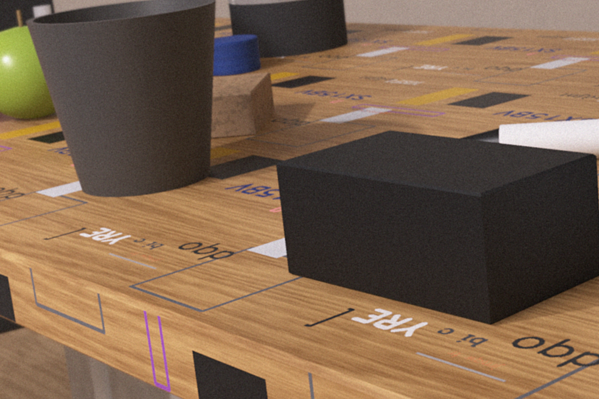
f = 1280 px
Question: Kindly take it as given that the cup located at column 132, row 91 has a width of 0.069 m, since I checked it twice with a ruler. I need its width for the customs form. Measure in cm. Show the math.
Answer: Actual span ~ 6.9 cm (from the question)
There's nothing to calculate: the width is 6.9 cm.
